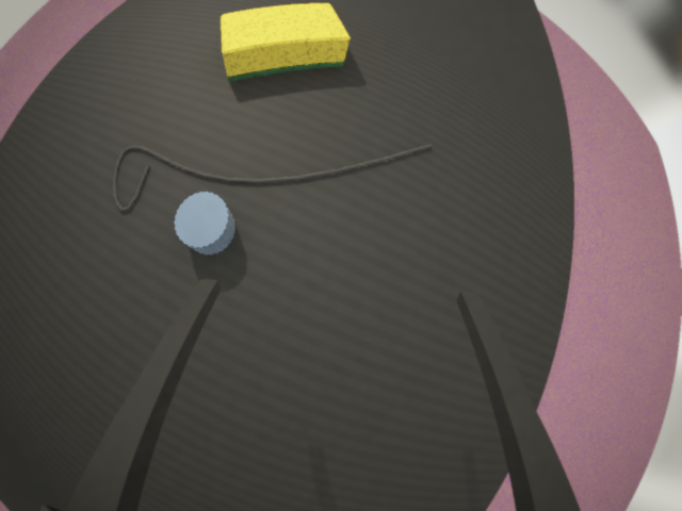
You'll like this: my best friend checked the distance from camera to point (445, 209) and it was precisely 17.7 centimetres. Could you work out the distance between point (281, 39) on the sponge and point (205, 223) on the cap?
13.6 centimetres
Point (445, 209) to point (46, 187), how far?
31.3 centimetres
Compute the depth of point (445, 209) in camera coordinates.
17.7 centimetres
